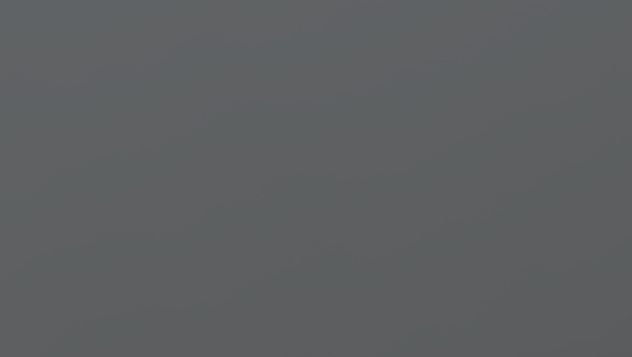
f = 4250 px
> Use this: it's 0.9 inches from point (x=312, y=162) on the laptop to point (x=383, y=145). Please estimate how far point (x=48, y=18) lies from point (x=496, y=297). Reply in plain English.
Straight line: 8 inches.
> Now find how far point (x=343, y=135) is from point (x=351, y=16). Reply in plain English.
It comes to 1.7 inches.
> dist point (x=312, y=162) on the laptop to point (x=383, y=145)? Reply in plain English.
You said it's 0.9 inches.
